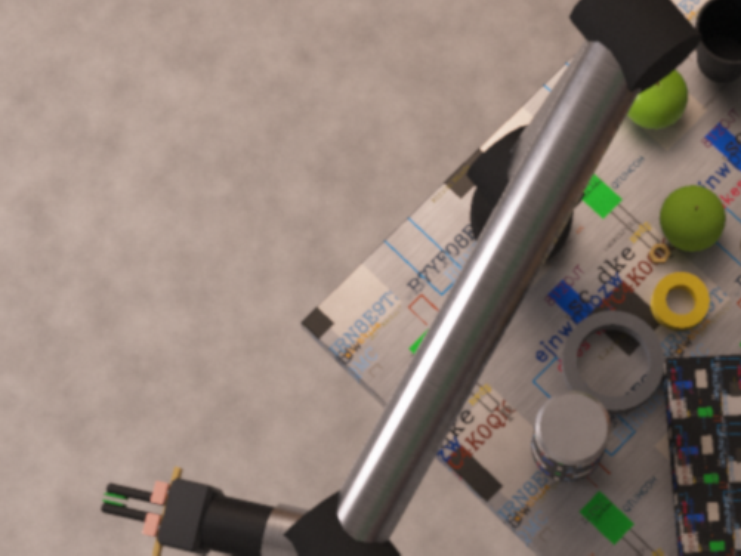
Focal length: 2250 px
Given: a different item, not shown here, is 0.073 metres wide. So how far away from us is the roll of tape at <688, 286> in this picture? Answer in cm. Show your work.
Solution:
True size ≈ 6.0 cm
Endpoints: (651, 301), (709, 301)
Apparent size = 709 - 651 = 58 px
Depth = focal length · true size / apparent size = 2250 · 6.0 / 58 = 232.8 cm
